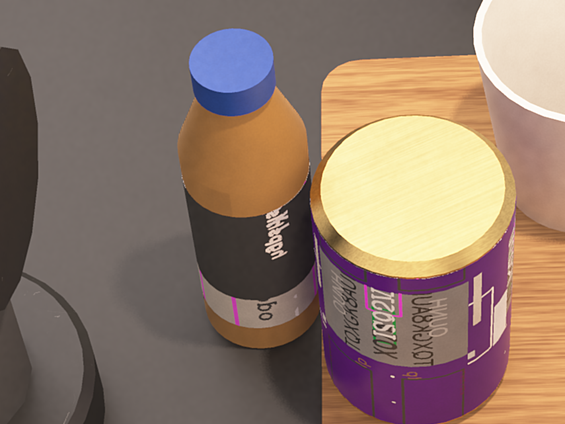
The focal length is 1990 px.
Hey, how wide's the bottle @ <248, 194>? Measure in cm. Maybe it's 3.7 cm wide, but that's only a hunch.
4.7 cm

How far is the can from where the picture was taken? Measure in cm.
69.4 cm

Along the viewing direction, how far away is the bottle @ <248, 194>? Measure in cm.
72.7 cm

